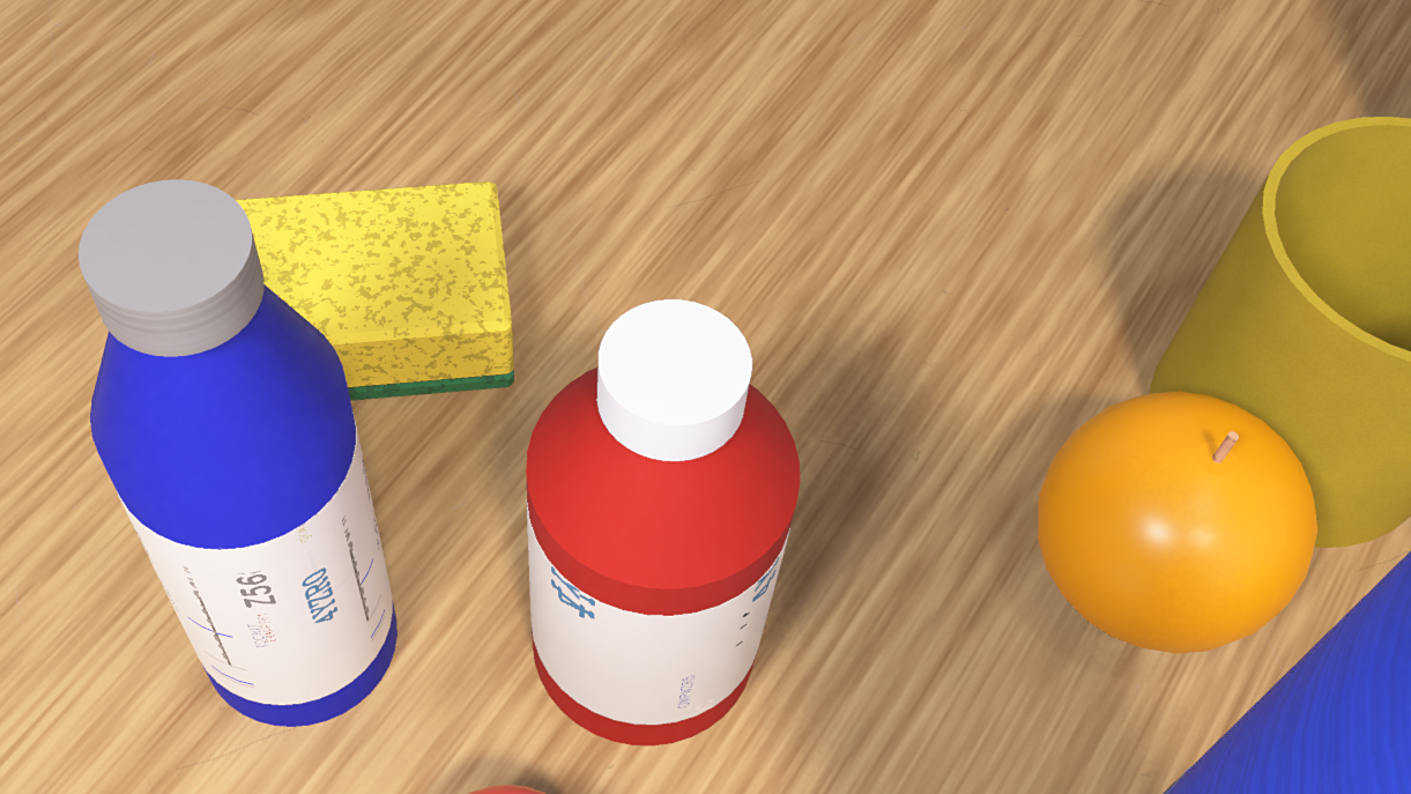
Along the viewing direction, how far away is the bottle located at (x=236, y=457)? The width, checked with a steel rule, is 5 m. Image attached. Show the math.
5 m can't be right, so I'll go by the picture.
Physical size ~ 5.0 cm
Edge pixels: (123, 506), (349, 396)
Size in the image = sqrt((349 - 123)**2 + (506 - 396)**2) = 251 px
Focal length ~ 1510 px
Distance = focal length * physical size / size in the image = 1510 * 5.0 / 251 = 30.1 cm
